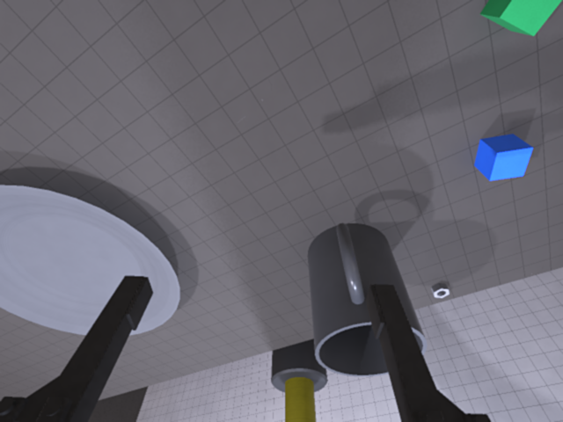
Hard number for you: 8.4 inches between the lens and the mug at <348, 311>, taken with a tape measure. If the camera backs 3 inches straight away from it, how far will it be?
It works out to 11.4 inches.

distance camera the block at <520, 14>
The camera is 6.4 inches from the block at <520, 14>.

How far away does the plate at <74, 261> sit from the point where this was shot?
The depth is 12.4 inches.

